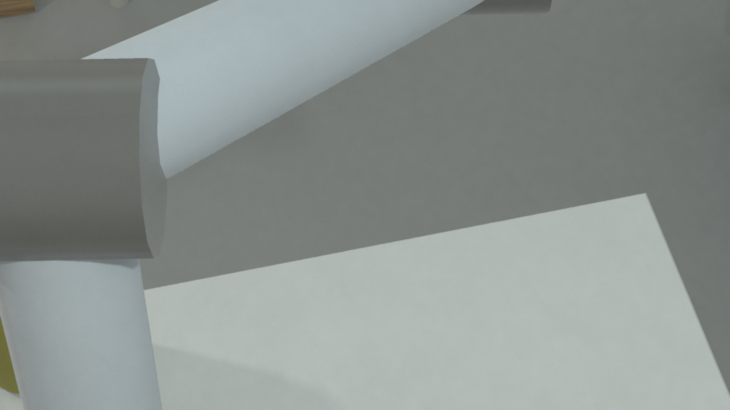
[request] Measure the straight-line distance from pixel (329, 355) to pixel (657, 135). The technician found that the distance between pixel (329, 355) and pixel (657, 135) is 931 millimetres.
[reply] 931 millimetres
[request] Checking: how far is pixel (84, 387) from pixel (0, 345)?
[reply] 414 millimetres
